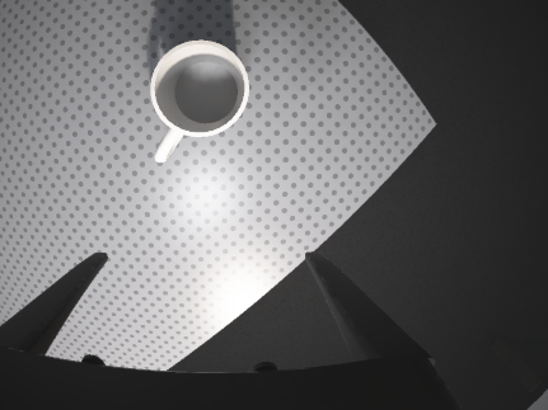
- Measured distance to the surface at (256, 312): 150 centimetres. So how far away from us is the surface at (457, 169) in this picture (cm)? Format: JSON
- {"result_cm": 143.2}
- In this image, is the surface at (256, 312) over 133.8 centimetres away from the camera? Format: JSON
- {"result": true}
